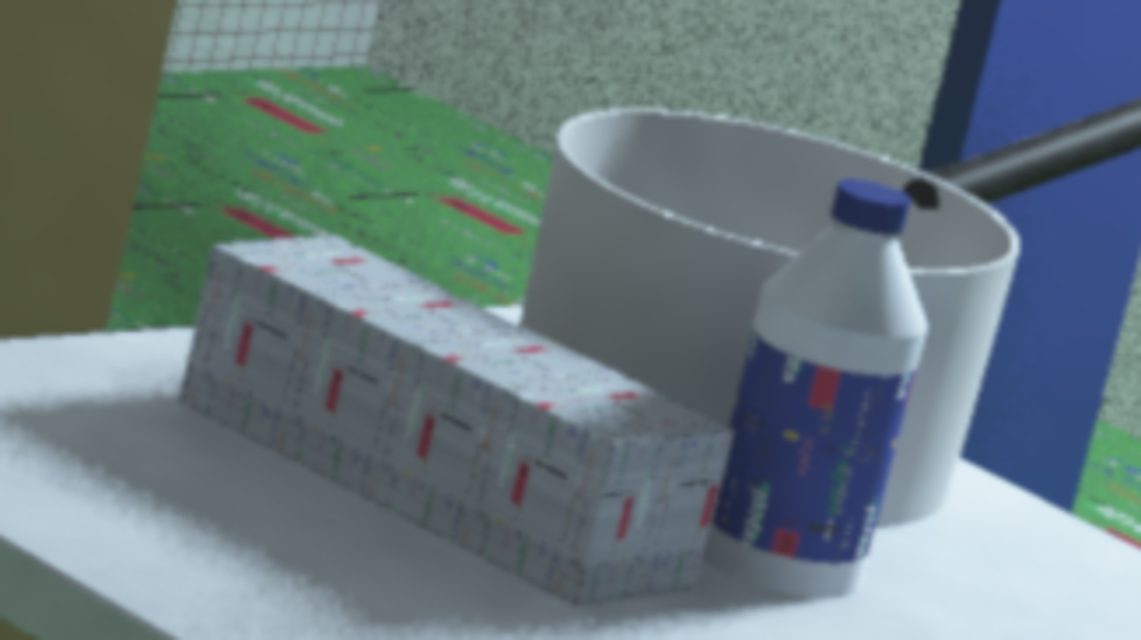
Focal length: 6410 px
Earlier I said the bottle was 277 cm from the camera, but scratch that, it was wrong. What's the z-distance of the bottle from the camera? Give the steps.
Actual size ≈ 6.7 cm
Edge pixels: (743, 366), (906, 407)
Size in pixels = √((906 − 743)² + (407 − 366)²) = 168 px
Depth = focal length × actual size ÷ size in pixels = 6410 × 6.7 ÷ 168 = 255.6 cm
